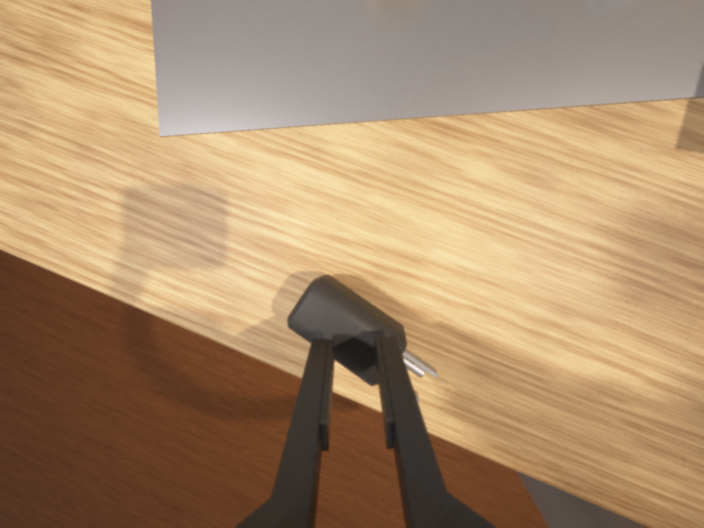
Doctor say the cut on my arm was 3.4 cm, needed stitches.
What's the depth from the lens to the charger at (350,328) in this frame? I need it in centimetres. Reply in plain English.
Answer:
11.1 cm or so.
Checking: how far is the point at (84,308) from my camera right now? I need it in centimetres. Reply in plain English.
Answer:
Approximately 121.3 cm.
